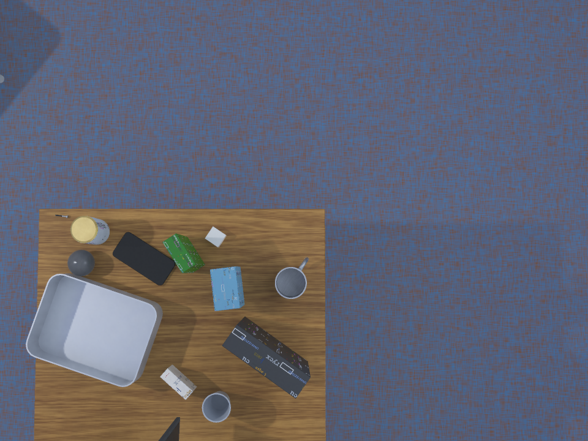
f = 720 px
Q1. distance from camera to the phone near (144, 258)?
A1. Roughly 6.1 ft

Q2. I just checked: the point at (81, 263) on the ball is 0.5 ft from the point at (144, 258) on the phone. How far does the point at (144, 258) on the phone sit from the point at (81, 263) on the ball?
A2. 0.5 ft

